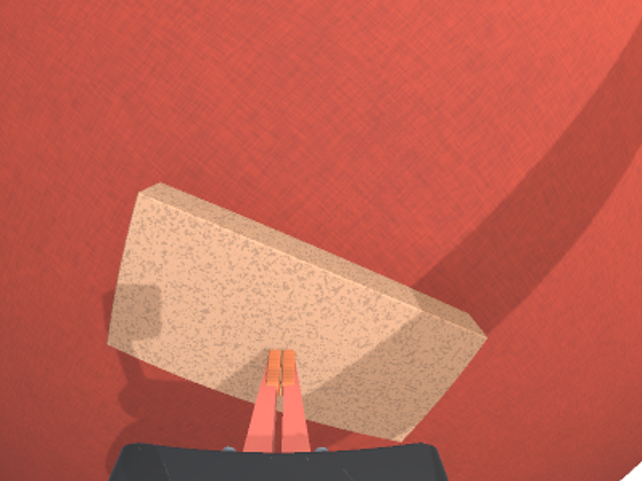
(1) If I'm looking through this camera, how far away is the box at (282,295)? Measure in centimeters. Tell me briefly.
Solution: Its depth is about 17.8 centimetres.
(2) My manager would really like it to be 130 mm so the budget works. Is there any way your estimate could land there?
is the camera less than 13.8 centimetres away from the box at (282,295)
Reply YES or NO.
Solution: NO.
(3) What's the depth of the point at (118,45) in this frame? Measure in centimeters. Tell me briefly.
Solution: Its depth is about 15.7 centimetres.
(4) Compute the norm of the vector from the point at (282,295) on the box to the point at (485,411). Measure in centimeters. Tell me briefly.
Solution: Somewhere around 23.4 centimetres.
